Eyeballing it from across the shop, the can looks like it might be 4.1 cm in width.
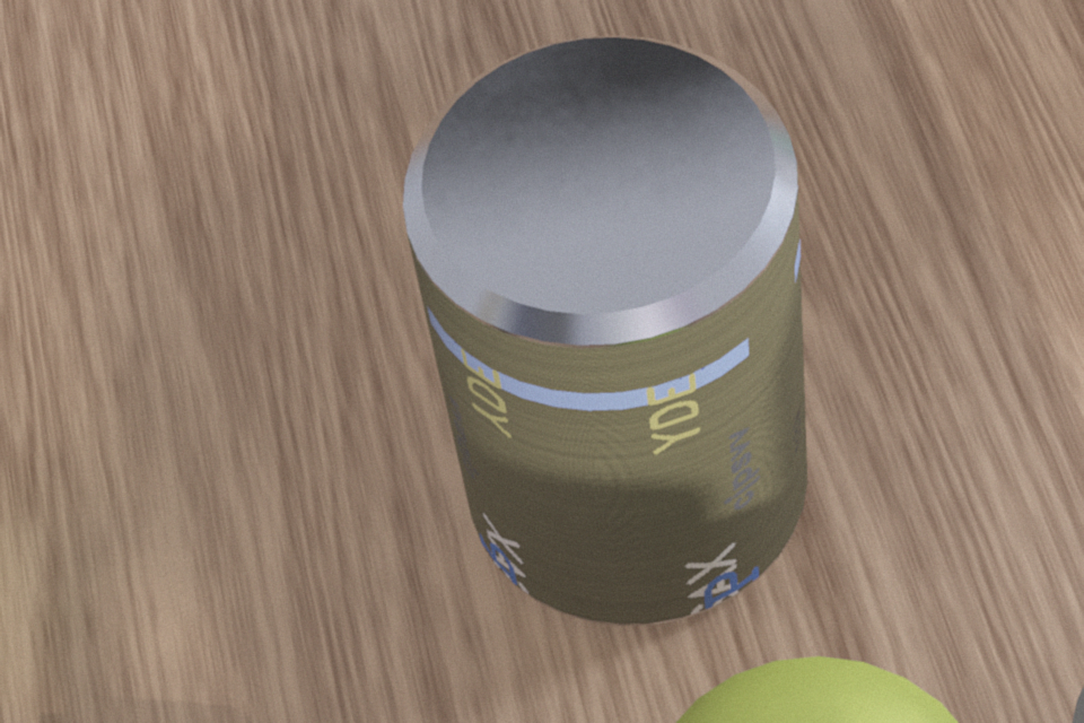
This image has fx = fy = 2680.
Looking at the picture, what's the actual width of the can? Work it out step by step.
Depth ~ 51.7 cm
Edges: (430, 337), (802, 324)
Span in the image = sqrt((802 - 430)**2 + (337 - 324)**2) = 372 px
True span = depth * span in the image / focal length = 51.7 * 372 / 2680 = 7.2 cm
